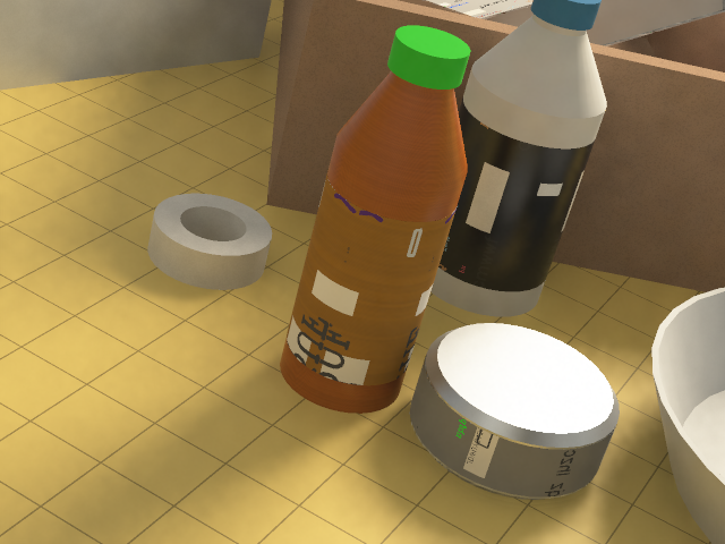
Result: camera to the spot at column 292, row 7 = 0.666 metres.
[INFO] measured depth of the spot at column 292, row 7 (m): 0.666
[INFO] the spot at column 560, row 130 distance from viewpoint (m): 0.5
